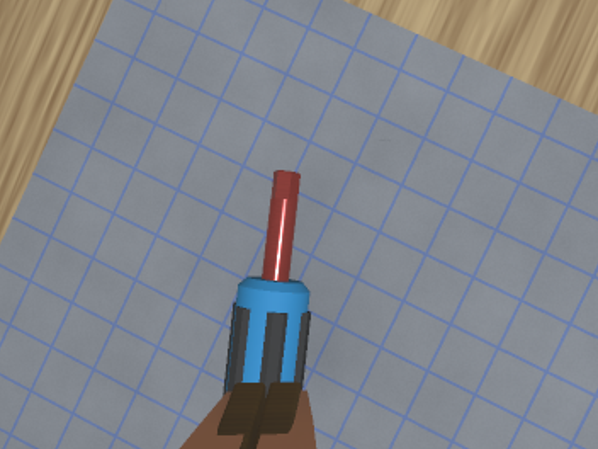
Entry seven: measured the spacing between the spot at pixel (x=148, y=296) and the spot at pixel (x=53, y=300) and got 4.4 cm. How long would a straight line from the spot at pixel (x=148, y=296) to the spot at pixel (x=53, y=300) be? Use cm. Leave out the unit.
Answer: 4.4
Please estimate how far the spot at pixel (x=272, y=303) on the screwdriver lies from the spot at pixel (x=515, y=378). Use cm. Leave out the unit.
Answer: 10.6
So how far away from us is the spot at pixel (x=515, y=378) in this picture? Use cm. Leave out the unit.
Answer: 26.7
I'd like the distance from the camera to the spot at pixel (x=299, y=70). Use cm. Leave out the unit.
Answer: 28.7
